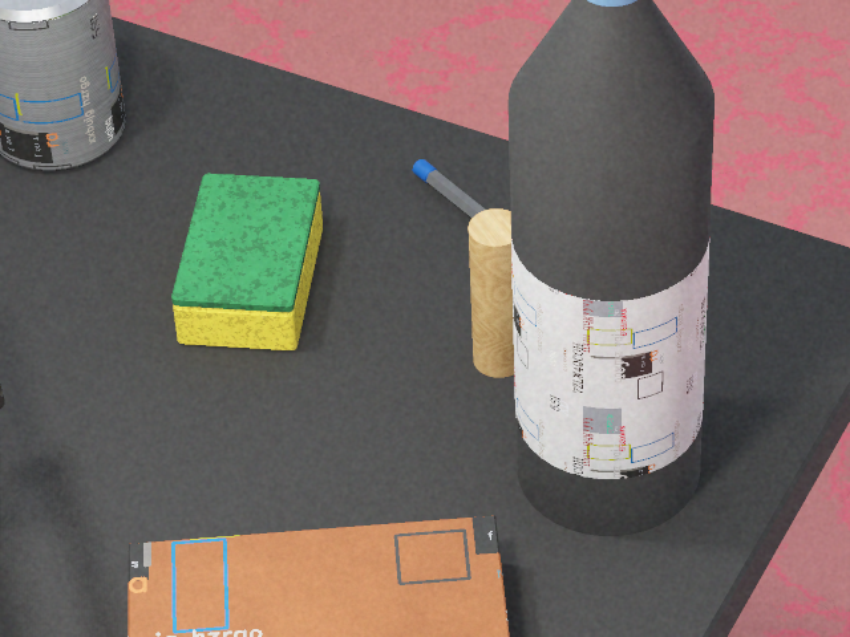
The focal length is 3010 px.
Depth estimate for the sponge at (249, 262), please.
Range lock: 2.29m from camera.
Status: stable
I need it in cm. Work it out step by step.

Depth = 229.0 cm (as stated)
Answer: 229.0 cm
